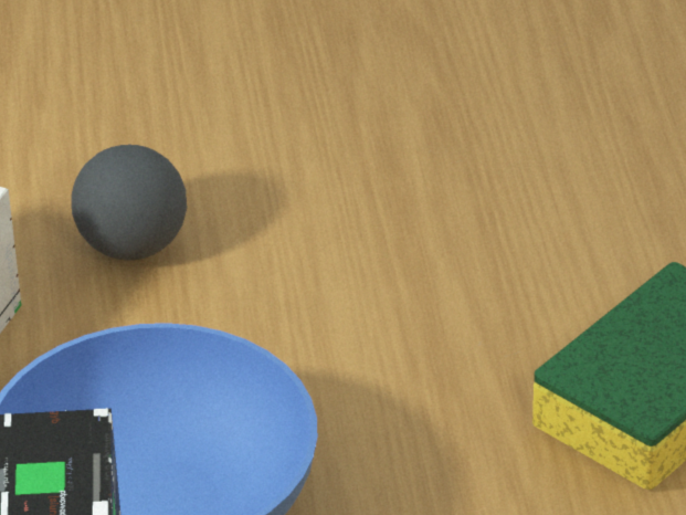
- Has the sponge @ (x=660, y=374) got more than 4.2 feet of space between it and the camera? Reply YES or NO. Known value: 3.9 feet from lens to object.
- NO
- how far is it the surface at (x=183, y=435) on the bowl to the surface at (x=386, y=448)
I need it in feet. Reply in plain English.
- I get 0.3 feet.
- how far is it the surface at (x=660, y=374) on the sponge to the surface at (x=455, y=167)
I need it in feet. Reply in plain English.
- I get 0.6 feet.
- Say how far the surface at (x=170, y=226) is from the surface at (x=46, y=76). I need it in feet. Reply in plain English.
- Straight line: 0.5 feet.
